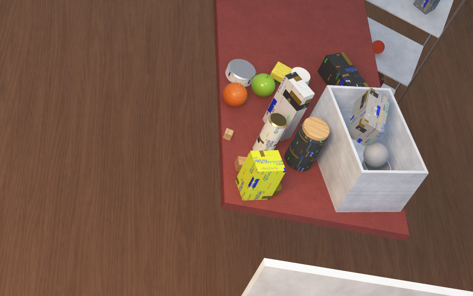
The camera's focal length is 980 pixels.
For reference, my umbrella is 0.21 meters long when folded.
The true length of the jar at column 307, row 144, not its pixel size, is 0.16 meters.
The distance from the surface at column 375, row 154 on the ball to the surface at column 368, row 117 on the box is 0.1 meters.
